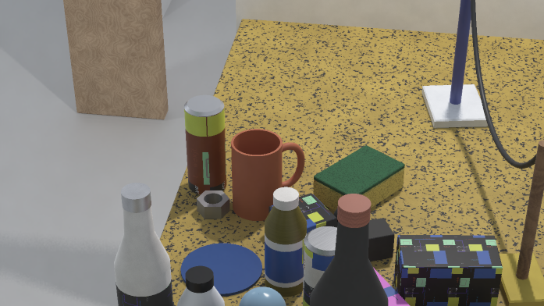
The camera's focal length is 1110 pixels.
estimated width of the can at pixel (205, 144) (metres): 0.05
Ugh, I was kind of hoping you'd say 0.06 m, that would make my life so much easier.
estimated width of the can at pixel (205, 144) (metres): 0.05
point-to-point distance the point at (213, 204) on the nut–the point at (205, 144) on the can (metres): 0.08
